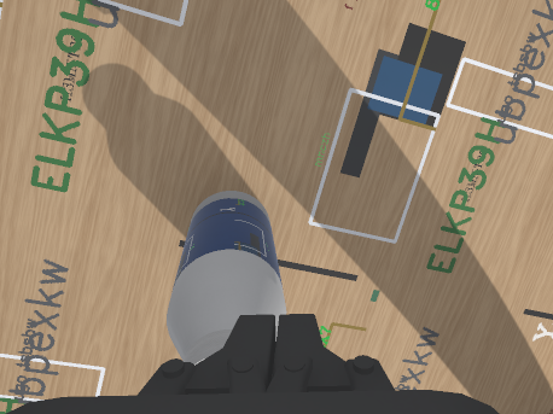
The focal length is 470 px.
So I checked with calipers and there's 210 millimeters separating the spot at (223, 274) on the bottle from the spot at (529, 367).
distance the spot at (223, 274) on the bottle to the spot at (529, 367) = 210 millimeters
